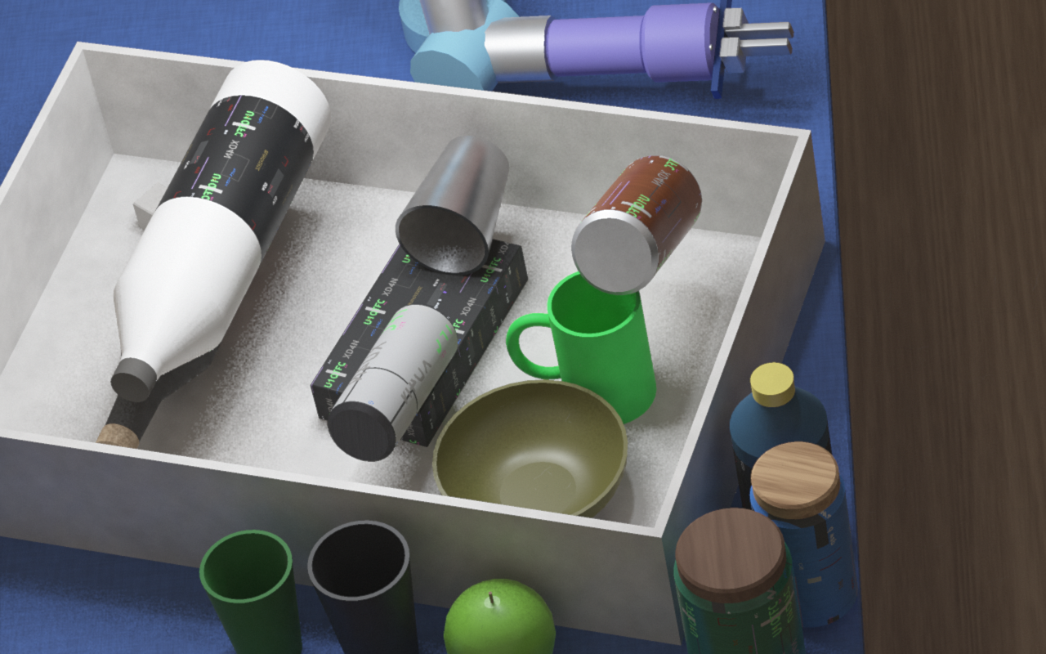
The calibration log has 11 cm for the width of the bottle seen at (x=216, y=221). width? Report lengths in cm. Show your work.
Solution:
Actual size = 11.0 cm (your figure)
No estimate is needed, so the answer is 11.0 cm.
